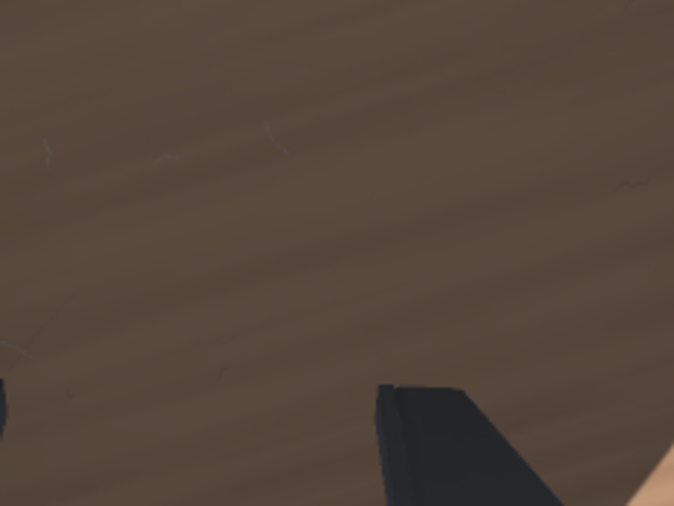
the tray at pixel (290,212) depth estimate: 9 cm
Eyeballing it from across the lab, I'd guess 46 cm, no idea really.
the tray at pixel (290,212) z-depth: 9 cm
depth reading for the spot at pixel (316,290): 10 cm
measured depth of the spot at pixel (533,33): 9 cm
